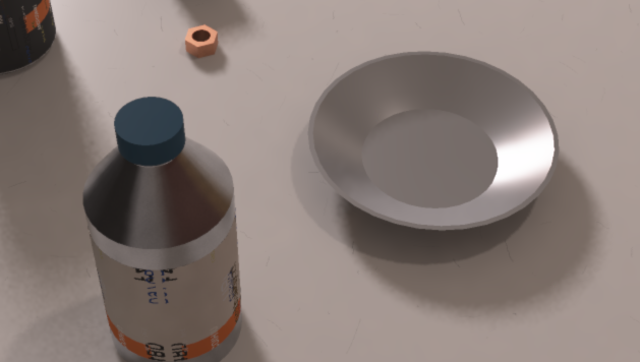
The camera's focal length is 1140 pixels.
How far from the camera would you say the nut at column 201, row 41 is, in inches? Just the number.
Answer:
29.7
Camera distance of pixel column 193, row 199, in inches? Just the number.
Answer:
19.9
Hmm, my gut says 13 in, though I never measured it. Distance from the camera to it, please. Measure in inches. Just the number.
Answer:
19.9
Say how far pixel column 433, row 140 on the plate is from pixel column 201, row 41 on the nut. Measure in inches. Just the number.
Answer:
6.9
